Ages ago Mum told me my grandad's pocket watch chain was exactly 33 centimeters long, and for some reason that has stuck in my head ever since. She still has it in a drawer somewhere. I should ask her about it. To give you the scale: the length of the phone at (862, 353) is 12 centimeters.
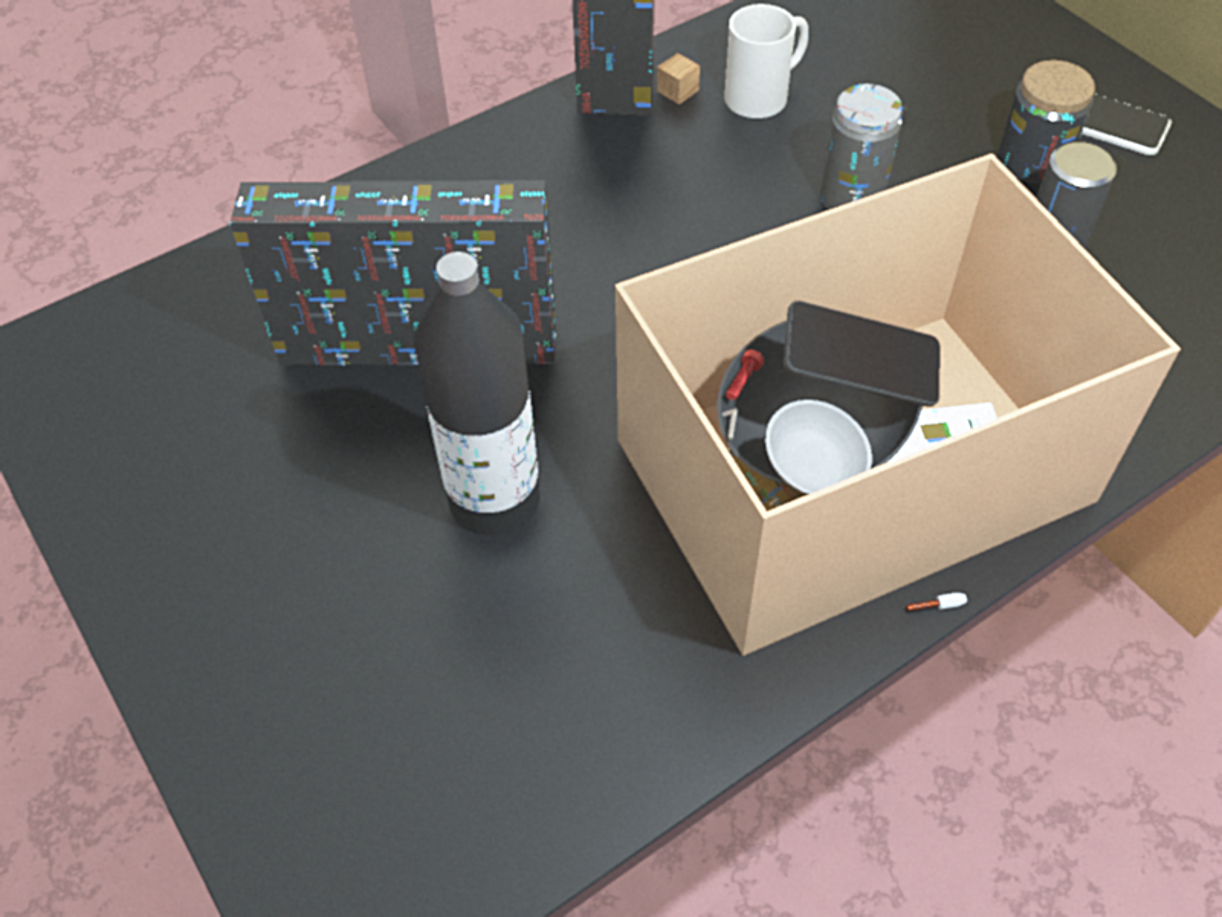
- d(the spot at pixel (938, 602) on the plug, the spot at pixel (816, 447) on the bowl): 16.2 centimeters.
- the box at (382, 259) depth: 99.3 centimeters.
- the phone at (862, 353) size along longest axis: 12 centimeters.
